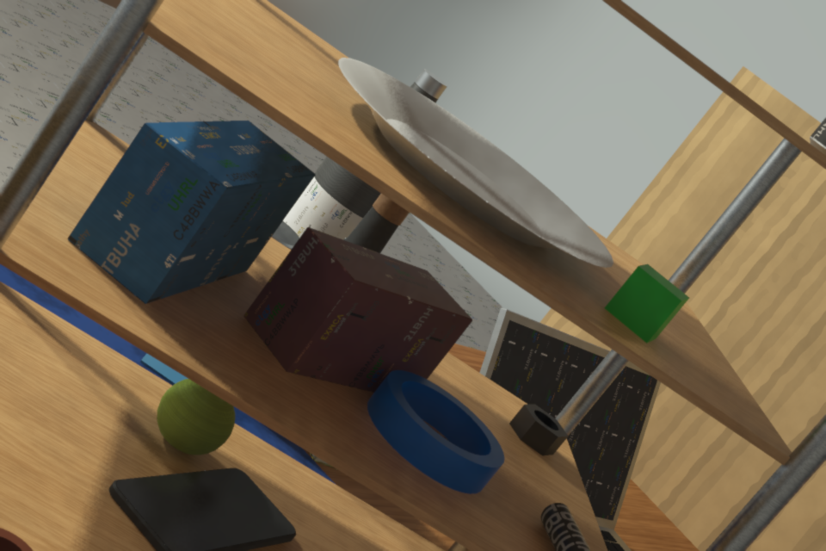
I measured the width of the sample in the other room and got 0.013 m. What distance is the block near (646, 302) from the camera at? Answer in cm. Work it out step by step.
Real span ~ 3.6 cm
Edge pixels: (624, 284), (669, 321)
Span in pixels = sqrt((669 - 624)**2 + (321 - 284)**2) = 58 px
Focal length ~ 1340 px
Depth = focal length * real span / span in pixels = 1340 * 3.6 / 58 = 83.2 cm
